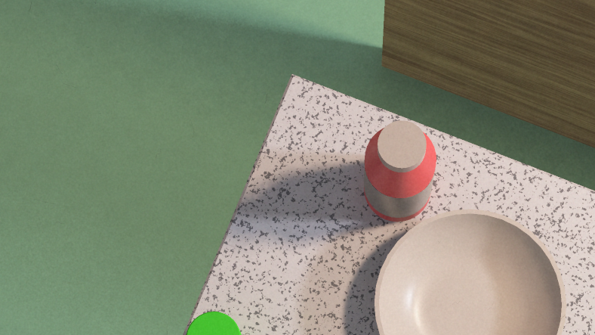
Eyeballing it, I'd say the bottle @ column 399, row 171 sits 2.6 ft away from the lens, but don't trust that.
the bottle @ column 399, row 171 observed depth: 4.1 ft.
